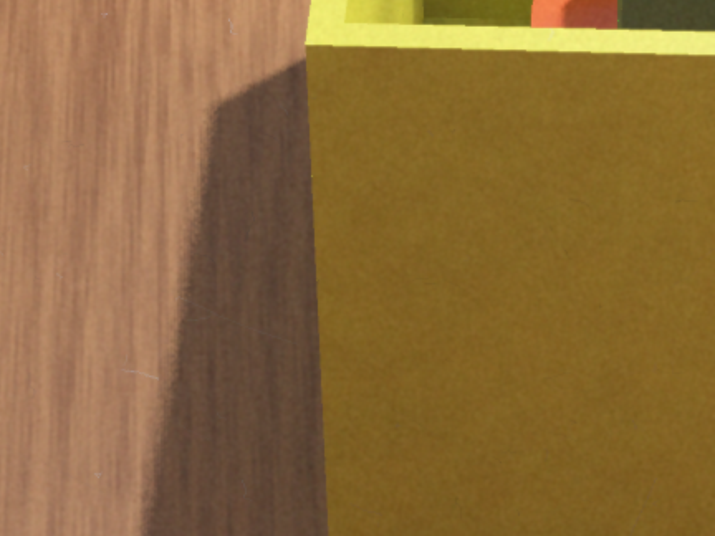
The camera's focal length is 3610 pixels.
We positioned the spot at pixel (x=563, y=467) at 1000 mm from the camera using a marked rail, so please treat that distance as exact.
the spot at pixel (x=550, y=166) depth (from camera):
928 mm
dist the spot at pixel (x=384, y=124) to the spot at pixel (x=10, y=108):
339 mm
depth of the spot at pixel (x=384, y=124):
922 mm
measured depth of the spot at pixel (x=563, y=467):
1000 mm
